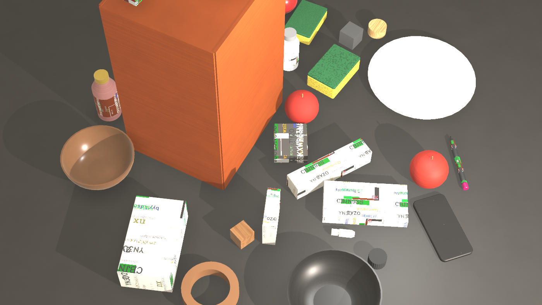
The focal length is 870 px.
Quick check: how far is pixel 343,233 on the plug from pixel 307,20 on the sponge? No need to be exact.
0.6 m

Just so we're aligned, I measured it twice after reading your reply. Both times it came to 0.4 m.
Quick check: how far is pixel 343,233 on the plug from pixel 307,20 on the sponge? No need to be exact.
0.4 m

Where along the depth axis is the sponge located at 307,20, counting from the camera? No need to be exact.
1.5 m

